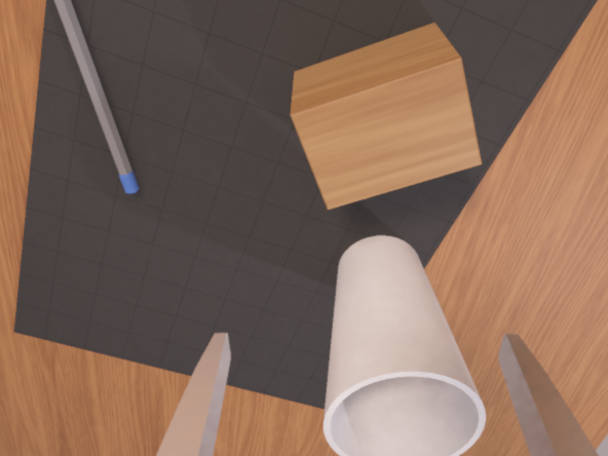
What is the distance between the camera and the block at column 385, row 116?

8.5 inches.

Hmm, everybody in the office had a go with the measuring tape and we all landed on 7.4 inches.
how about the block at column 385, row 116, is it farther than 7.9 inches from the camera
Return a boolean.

False

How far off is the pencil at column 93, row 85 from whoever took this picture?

9 inches.

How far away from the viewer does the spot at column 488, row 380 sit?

13.4 inches.

